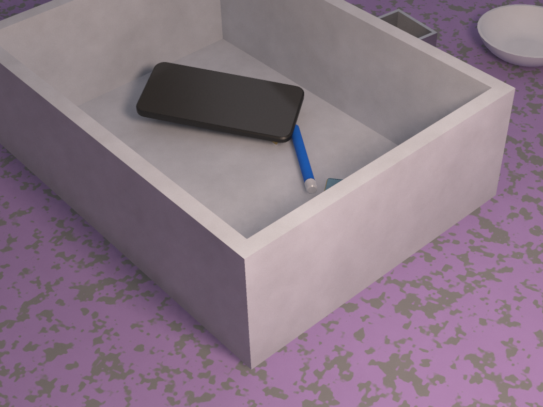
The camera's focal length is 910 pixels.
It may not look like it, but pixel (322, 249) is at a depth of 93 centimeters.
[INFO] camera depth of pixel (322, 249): 93 centimeters
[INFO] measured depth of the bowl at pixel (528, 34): 142 centimeters
